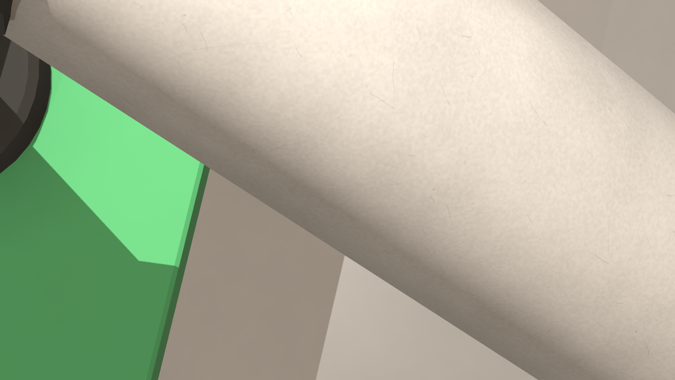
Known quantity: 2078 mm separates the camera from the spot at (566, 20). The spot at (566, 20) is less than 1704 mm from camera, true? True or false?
False
